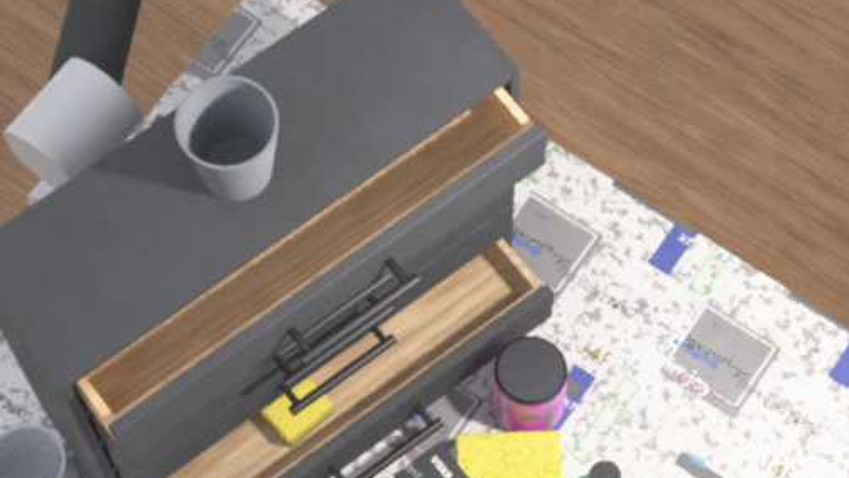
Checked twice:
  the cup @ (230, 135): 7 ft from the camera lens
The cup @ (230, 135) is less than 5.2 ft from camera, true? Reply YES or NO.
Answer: NO
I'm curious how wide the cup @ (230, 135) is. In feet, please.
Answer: 0.3 ft
